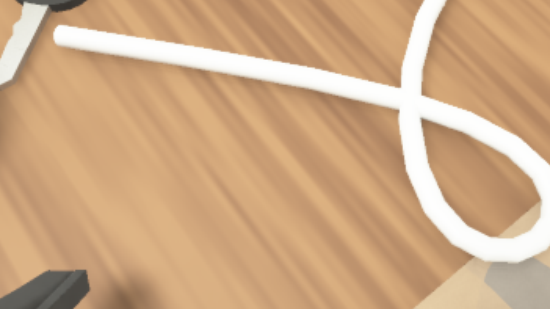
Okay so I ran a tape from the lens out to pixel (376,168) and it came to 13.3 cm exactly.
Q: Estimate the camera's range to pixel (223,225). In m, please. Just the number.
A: 0.129
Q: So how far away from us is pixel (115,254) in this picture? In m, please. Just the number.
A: 0.128
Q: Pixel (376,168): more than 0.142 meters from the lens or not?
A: No.
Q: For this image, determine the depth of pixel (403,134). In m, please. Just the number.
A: 0.132
